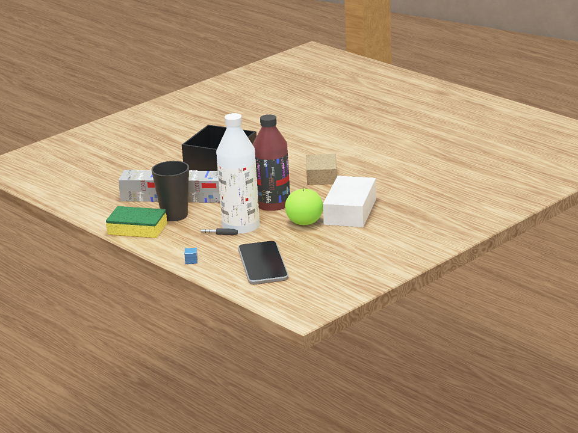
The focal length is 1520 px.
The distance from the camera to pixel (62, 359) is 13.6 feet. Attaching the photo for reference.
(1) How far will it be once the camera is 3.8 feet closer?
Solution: 9.8 feet
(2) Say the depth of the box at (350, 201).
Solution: ~9 feet
